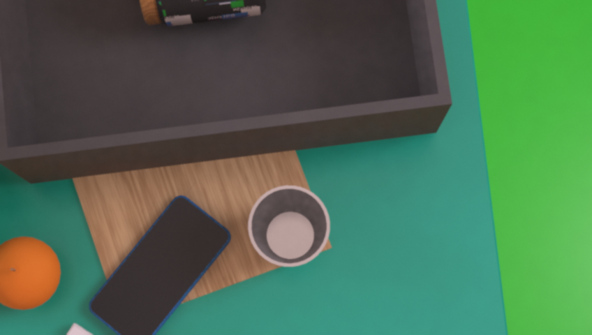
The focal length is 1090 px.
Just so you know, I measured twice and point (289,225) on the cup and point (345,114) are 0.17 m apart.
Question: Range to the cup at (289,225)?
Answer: 1.19 m

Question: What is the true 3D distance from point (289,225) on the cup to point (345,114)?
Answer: 0.17 m

